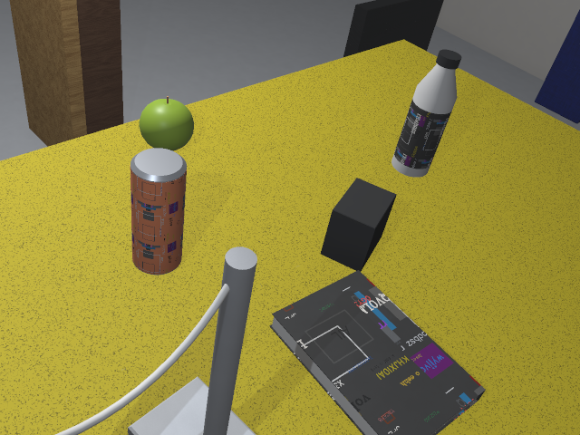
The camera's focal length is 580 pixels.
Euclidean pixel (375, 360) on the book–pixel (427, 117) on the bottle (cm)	36.7
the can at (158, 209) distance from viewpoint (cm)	55.6
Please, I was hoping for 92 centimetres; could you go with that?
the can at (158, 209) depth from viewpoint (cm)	55.6
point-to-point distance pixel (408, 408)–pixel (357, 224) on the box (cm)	20.3
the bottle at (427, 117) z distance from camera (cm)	77.9
